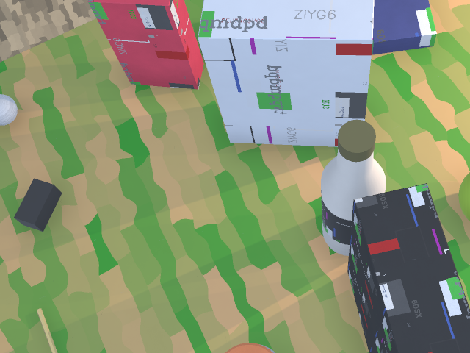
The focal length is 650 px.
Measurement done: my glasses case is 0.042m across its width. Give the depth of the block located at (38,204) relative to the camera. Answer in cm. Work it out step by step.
Physical size ~ 3.6 cm
Endpoints: (24, 197), (52, 211)
Apparent size = sqrt((52 - 24)**2 + (211 - 197)**2) = 31 px
Depth = focal length * physical size / apparent size = 650 * 3.6 / 31 = 75.5 cm
